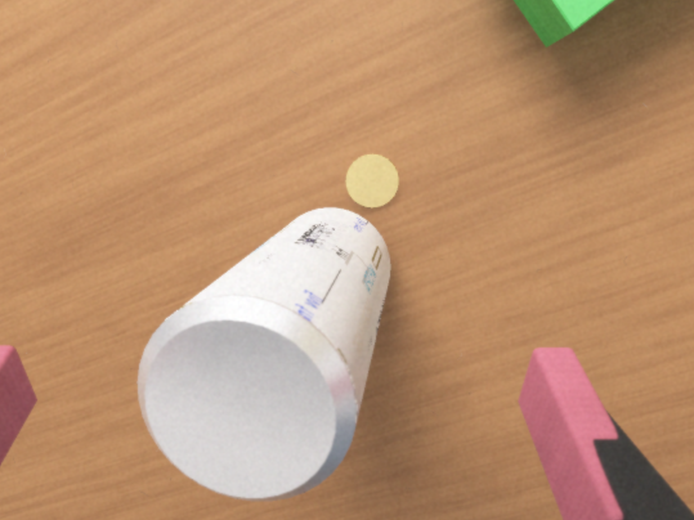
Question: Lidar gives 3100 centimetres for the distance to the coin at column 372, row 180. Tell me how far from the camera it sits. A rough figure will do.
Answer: 3100 centimetres can't be right. It looks like about 24 centimetres.

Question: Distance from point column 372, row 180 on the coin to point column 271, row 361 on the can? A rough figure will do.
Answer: 13 centimetres.

